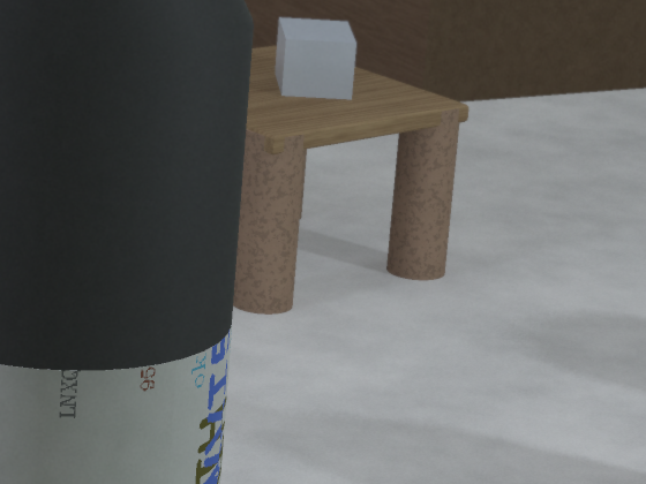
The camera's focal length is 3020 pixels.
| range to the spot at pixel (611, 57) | 4.1 metres |
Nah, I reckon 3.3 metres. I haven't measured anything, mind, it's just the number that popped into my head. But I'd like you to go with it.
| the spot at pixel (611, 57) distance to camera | 4.1 metres |
